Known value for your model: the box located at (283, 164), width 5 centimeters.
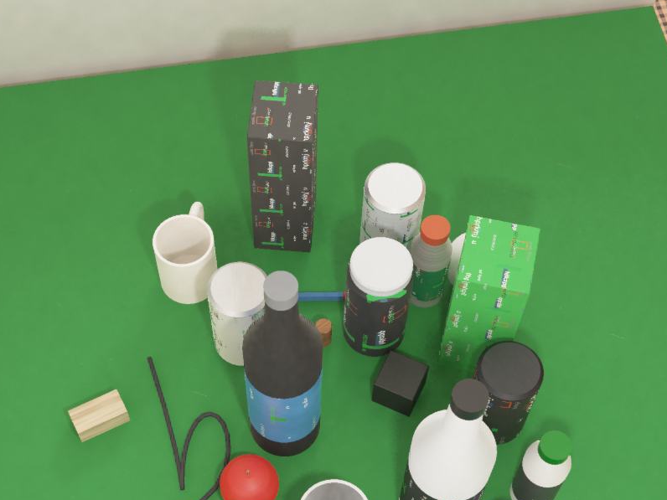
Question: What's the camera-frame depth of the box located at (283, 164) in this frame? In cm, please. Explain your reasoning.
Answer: Actual size = 5.0 cm (from the question)
Edge pixels: (249, 165), (316, 167)
Size in the image = √((316 − 249)² + (167 − 165)²) = 67 px
Focal length ≈ 1180 px
Depth = focal length × actual size / size in the image = 1180 × 5.0 / 67 = 88.1 cm
